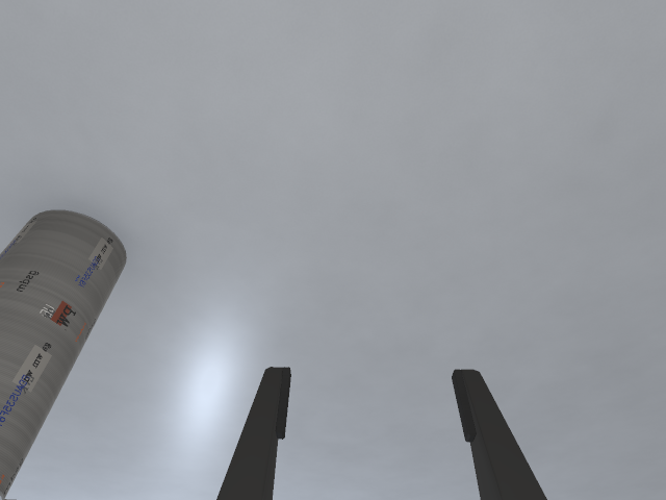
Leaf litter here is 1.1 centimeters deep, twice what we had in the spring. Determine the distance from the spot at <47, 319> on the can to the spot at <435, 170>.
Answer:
approximately 19 centimeters
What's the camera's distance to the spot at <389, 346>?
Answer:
approximately 31.2 centimeters
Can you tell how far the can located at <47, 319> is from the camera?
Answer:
approximately 18.2 centimeters
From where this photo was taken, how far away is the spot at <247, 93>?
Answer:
approximately 18.6 centimeters
